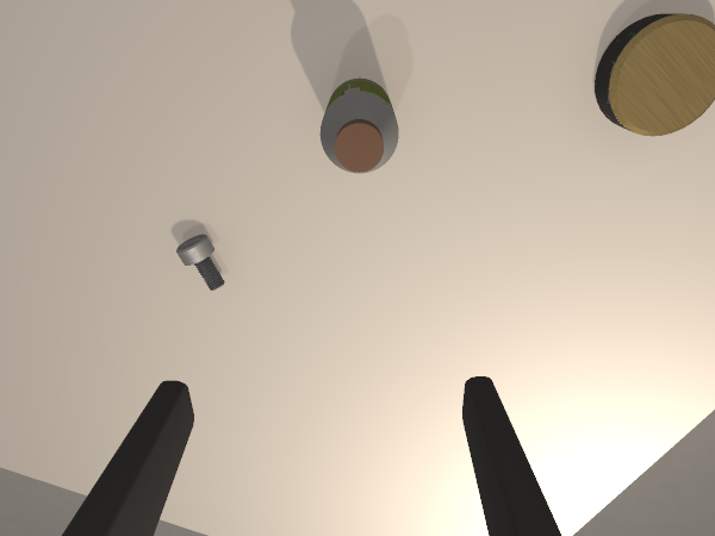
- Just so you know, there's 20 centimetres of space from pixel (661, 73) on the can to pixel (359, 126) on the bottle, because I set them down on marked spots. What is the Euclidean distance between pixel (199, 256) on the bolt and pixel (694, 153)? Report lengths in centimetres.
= 36.5
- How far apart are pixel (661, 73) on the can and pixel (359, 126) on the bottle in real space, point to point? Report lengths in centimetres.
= 20
